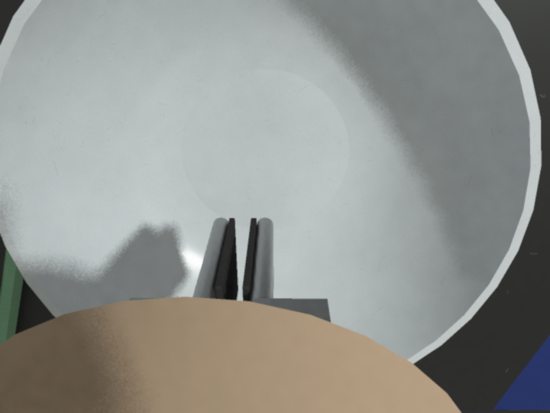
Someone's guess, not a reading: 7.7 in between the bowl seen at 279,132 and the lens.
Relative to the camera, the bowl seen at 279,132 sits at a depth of 7.1 in.
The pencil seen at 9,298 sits 8.2 in from the camera.
